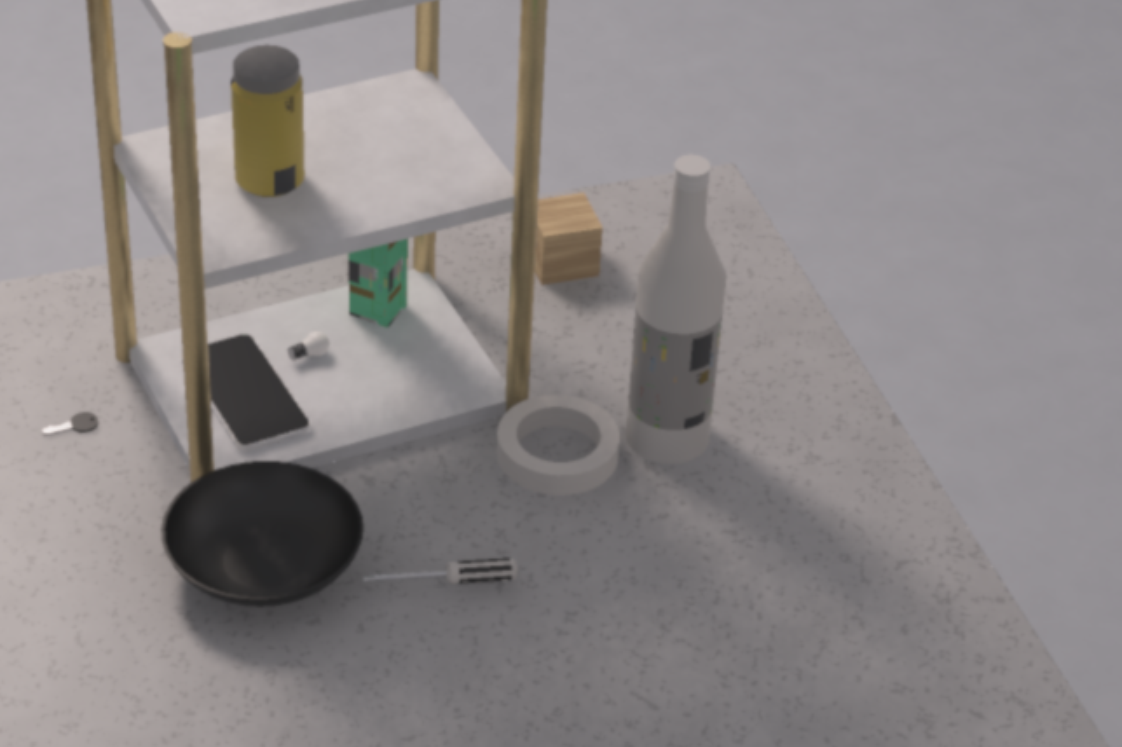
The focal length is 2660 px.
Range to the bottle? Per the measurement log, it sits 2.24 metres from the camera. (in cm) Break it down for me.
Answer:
Distance ≈ 224.0 cm (your figure)
So the depth is 224.0 cm.
